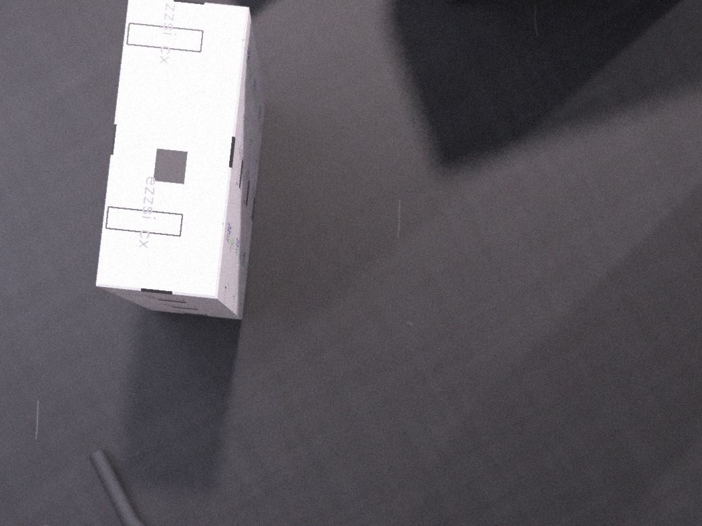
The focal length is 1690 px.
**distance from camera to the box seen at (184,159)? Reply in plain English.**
I'd estimate 493mm.

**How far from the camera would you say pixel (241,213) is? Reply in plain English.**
I'd estimate 575mm.

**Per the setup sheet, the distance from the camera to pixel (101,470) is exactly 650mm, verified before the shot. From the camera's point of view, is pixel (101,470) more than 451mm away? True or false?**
True.

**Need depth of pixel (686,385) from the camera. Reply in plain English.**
663mm from the camera.

